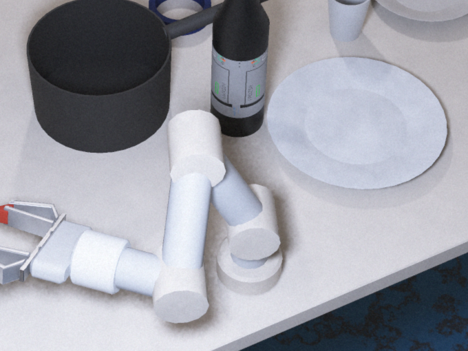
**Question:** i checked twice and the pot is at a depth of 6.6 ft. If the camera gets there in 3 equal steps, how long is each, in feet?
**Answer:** 2.2 ft

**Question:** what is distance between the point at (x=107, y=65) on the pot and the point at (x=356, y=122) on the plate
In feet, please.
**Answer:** 1.2 ft

